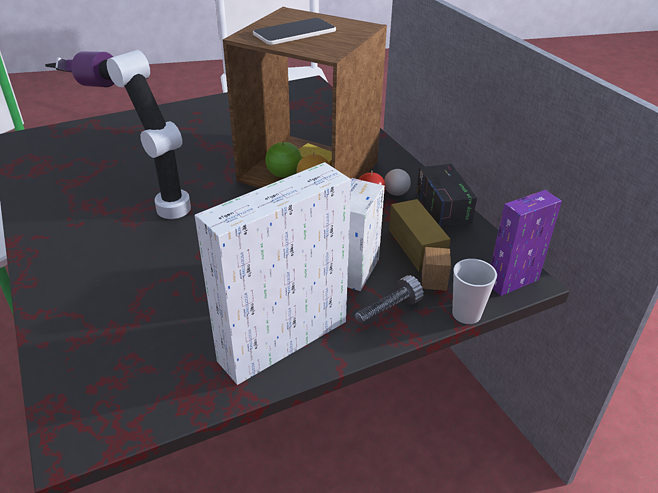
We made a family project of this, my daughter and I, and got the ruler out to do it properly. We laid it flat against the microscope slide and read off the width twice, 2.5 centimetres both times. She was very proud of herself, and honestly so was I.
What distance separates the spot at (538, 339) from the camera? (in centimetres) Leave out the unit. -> 160.1
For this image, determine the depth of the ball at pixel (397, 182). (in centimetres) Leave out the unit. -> 128.5
